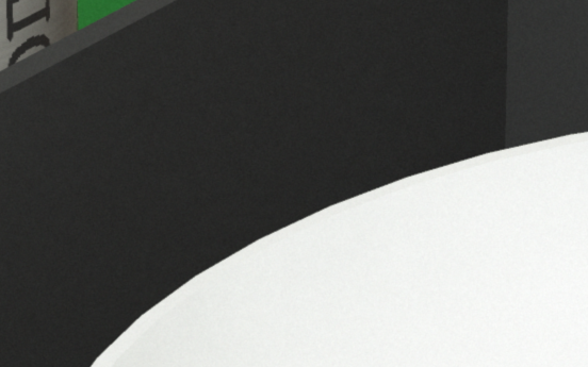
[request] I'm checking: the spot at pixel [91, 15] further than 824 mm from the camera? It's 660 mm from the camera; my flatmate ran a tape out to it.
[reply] No.
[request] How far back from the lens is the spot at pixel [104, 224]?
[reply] About 476 mm.
